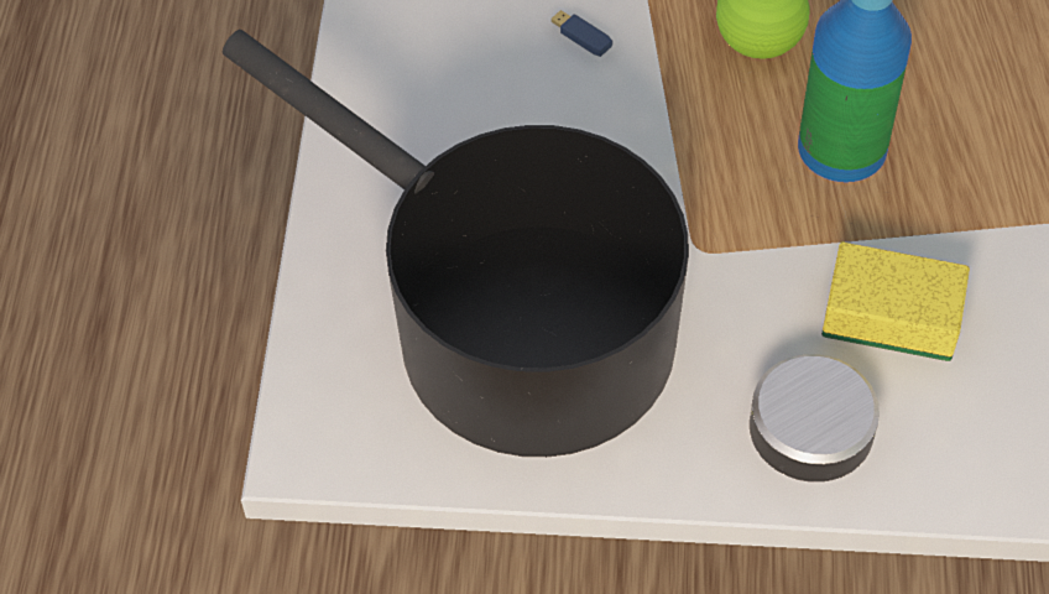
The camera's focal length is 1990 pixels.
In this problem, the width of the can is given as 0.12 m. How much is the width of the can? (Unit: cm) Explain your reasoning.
True span = 12.0 cm (as stated)
There's nothing to calculate: the width is 12.0 cm.
